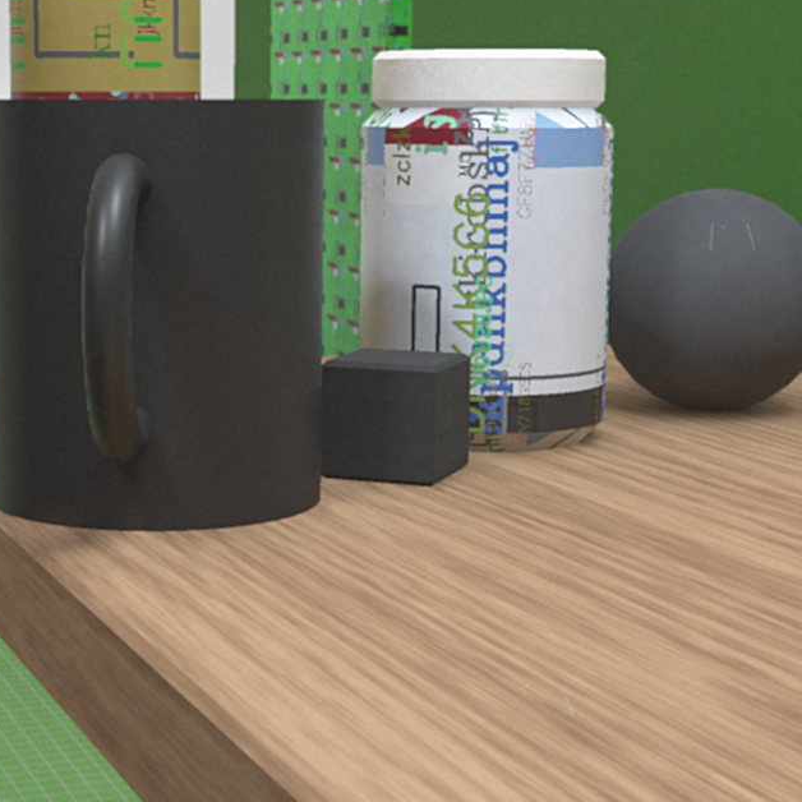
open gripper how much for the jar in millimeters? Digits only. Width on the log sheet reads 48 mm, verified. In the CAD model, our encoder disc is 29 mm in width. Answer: 48
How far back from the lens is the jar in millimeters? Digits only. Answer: 377
